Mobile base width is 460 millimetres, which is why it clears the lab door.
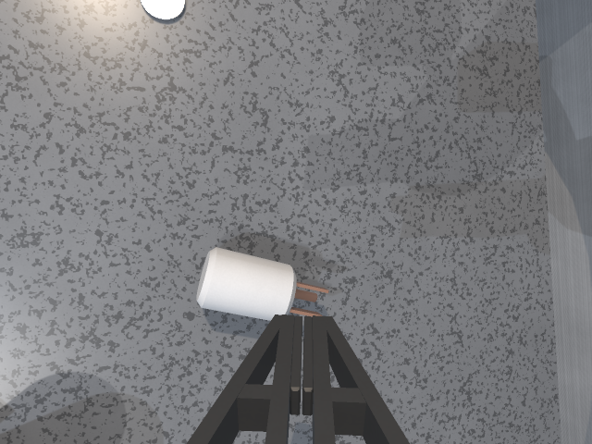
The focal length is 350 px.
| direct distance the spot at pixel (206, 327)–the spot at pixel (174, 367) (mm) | 24 |
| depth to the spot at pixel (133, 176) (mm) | 169 |
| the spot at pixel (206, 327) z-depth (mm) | 181 |
